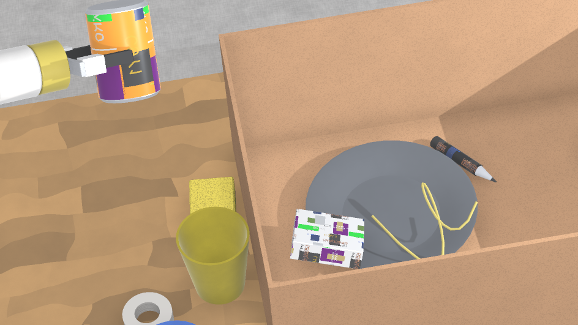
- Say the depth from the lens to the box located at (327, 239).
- Relative to the camera, the box located at (327, 239) sits at a depth of 1.85 m.
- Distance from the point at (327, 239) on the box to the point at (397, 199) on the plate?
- From the point at (397, 199) on the plate to the point at (327, 239) on the box it is 0.15 m.
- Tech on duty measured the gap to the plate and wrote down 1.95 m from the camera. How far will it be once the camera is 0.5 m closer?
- Going by the figure you gave, it's 1.45 m.
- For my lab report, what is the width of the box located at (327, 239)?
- The width across the box located at (327, 239) works out to 0.09 m.
